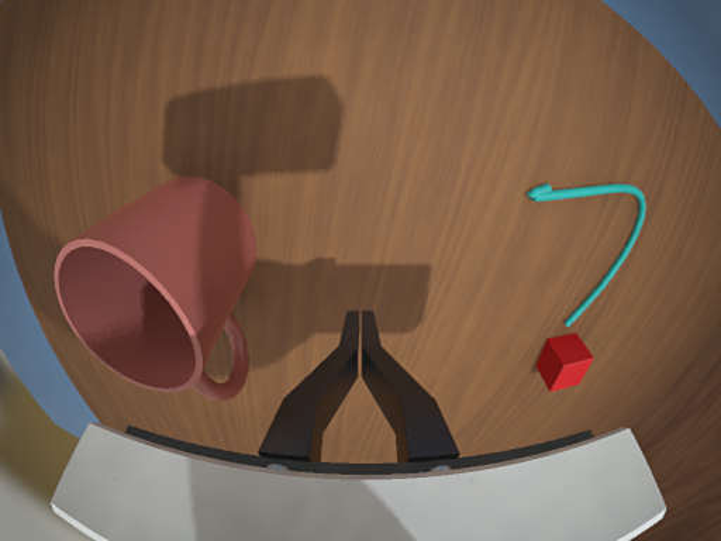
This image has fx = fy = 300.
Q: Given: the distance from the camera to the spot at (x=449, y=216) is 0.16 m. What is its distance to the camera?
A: 0.16 m
